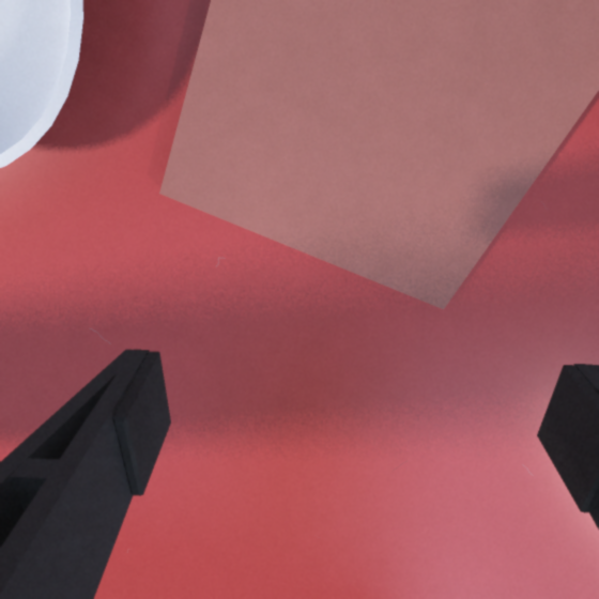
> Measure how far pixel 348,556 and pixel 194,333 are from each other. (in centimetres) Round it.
17
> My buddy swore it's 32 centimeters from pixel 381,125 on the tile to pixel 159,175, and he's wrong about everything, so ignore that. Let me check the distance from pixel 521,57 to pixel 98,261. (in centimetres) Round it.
15
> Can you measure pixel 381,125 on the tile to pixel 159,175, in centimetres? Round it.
7
